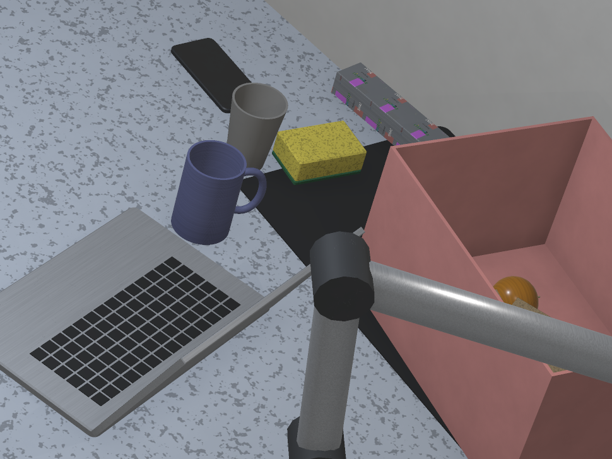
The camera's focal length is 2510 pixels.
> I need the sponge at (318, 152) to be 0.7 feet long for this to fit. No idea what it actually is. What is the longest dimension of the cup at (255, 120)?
0.3 feet
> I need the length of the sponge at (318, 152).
0.4 feet
